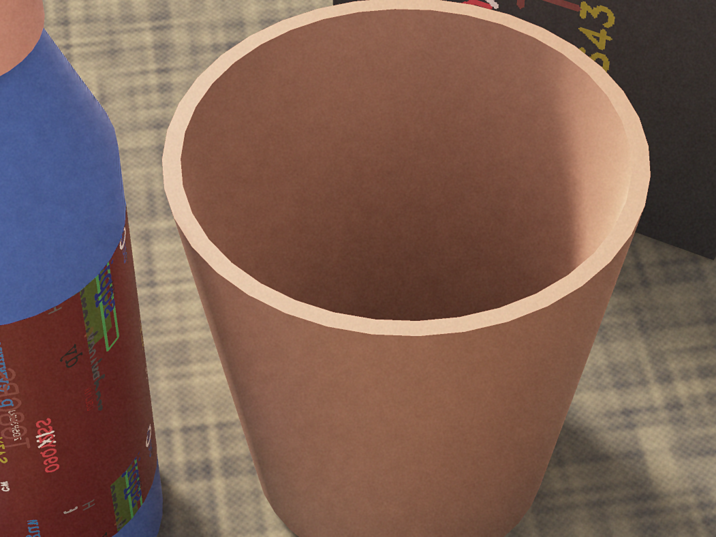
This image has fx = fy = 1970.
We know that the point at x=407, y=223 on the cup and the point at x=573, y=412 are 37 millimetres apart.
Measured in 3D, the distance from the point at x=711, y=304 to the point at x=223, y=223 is 84 millimetres.
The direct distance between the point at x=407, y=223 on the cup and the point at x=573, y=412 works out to 37 millimetres.
